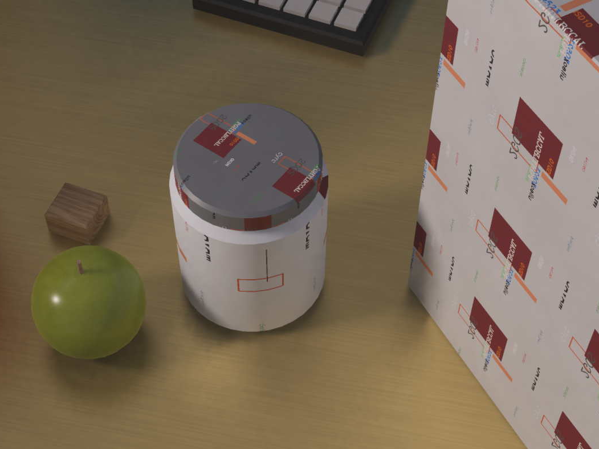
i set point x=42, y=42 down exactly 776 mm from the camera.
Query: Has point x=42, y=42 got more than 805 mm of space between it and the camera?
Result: No.
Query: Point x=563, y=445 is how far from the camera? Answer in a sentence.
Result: Measured from the camera, point x=563, y=445 is 562 mm away.
